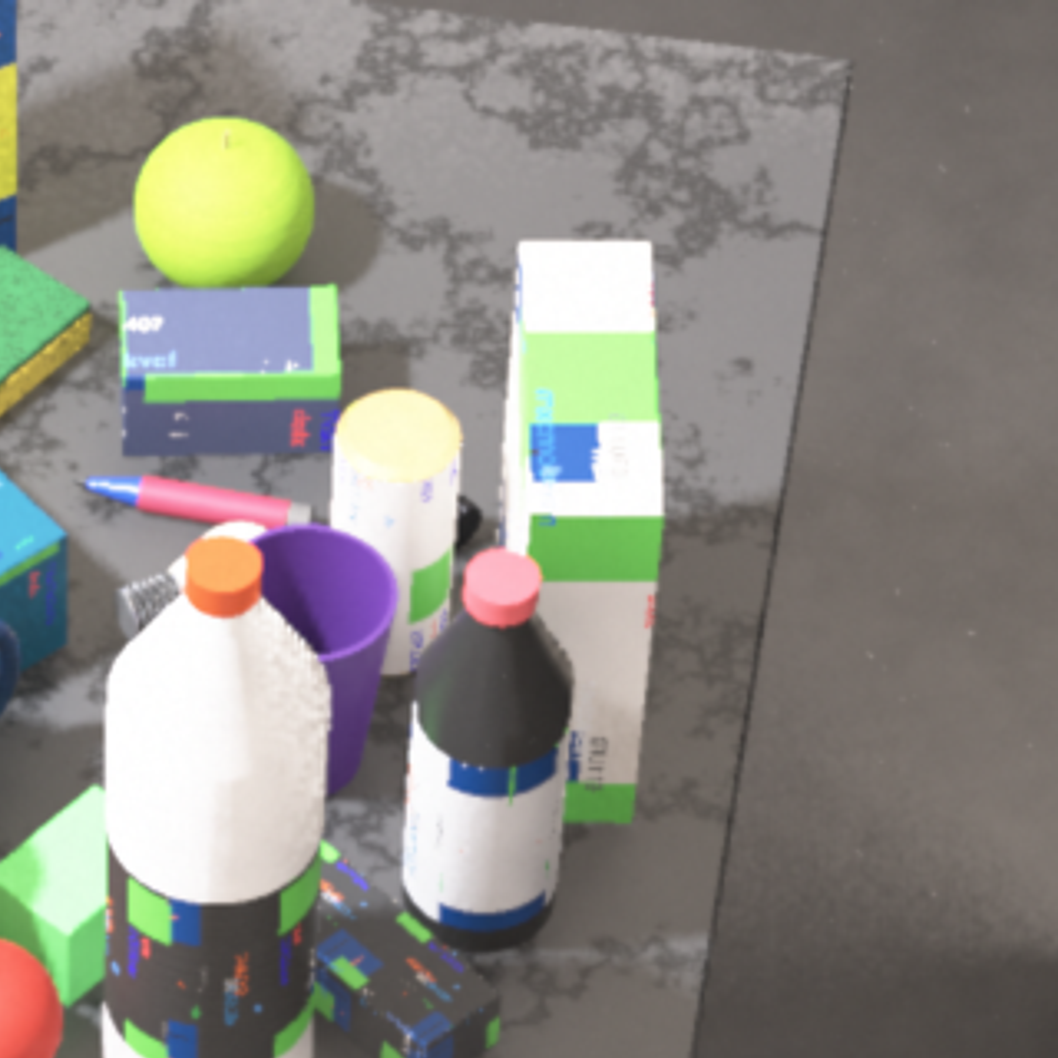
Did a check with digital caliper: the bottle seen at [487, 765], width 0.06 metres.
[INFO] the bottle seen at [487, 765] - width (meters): 0.06
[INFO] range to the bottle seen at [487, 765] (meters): 2.8
